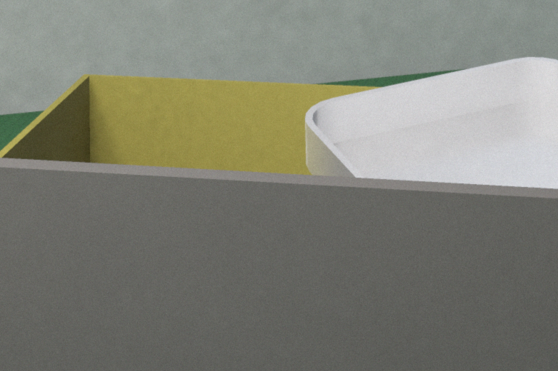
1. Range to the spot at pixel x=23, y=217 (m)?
1.25 m
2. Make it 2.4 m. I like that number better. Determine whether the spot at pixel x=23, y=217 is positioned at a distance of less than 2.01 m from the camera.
yes
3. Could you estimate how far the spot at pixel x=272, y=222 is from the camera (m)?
1.23 m
